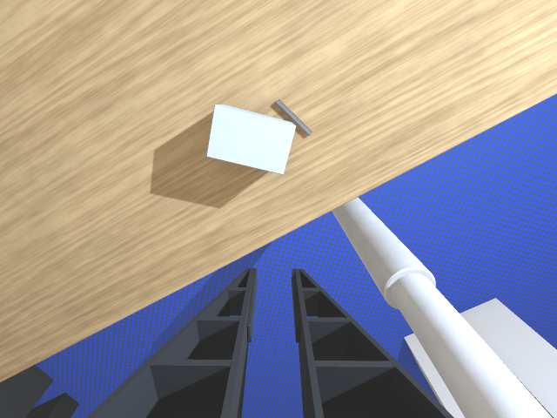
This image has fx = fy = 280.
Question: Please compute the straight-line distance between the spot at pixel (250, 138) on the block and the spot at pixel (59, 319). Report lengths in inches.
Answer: 18.9 in

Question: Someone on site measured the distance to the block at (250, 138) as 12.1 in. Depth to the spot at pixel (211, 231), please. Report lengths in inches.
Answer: 16.5 in

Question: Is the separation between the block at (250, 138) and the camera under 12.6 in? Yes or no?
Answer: Yes

